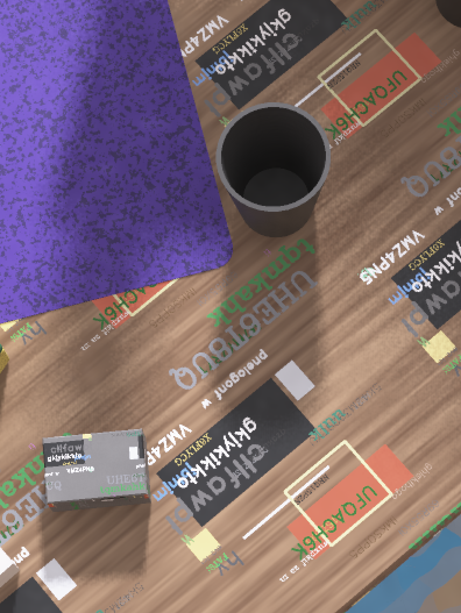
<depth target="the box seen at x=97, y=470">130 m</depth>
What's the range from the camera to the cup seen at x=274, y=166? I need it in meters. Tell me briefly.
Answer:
Approximately 1.34 m.
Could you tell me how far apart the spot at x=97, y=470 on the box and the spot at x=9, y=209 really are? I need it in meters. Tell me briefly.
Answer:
Around 0.19 m.
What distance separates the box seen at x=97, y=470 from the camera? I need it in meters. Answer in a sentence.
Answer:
Roughly 1.26 m. The 130 m figure must have the wrong number or unit.
